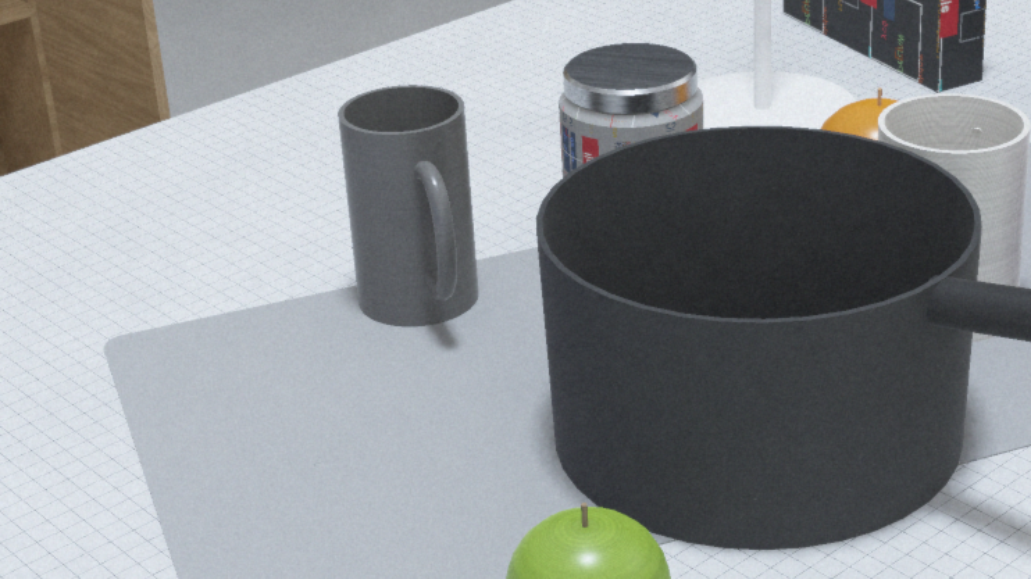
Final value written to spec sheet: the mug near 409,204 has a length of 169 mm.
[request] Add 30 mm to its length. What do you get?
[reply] That would be 199 mm.
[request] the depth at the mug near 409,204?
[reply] It's 1293 mm away.
